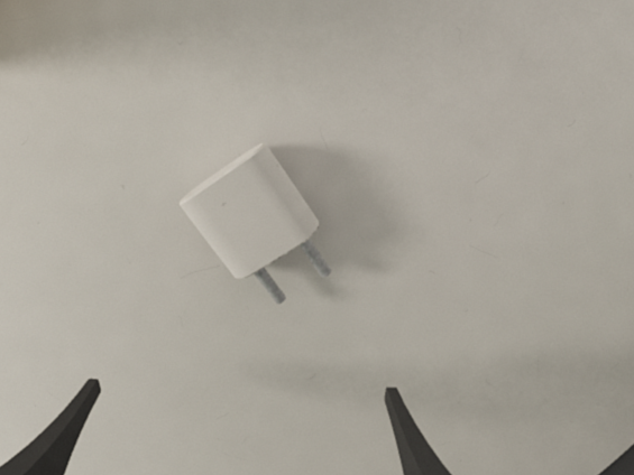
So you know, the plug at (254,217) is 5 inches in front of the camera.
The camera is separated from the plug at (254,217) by 5 inches.
